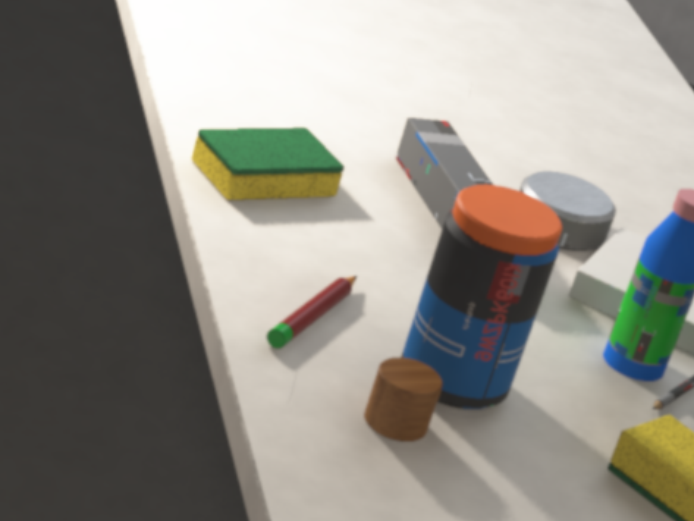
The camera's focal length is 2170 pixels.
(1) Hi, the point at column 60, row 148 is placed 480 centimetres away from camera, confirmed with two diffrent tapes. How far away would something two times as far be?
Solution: Going by the figure you gave, it's 960 centimetres.
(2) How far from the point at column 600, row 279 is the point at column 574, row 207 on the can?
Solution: I get 14 centimetres.
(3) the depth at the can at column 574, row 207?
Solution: 248 centimetres from the camera.
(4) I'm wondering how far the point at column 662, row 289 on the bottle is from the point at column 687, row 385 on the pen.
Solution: It comes to 12 centimetres.
